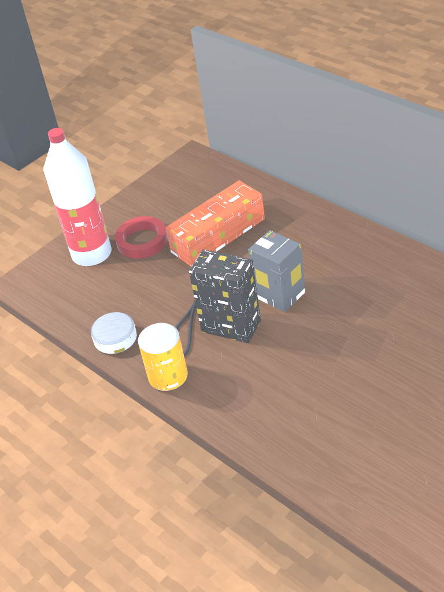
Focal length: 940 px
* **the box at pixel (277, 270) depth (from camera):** 1.74 meters
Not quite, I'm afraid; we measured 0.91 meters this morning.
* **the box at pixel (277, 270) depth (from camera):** 0.91 meters
